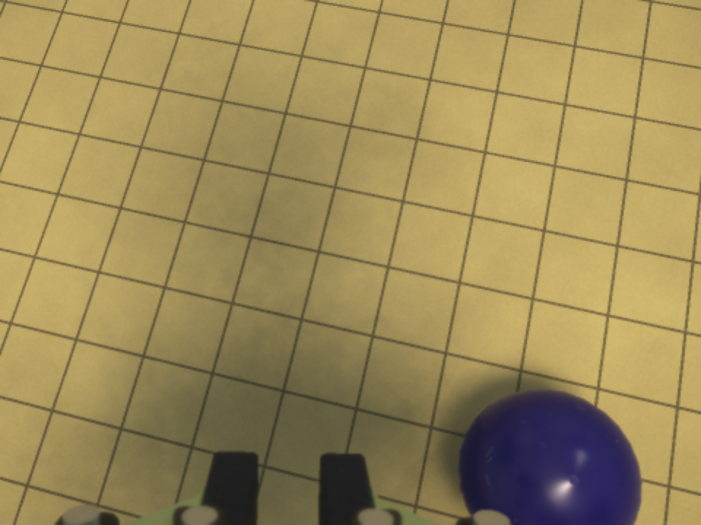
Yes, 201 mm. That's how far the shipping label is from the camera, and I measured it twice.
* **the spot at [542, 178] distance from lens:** 214 mm
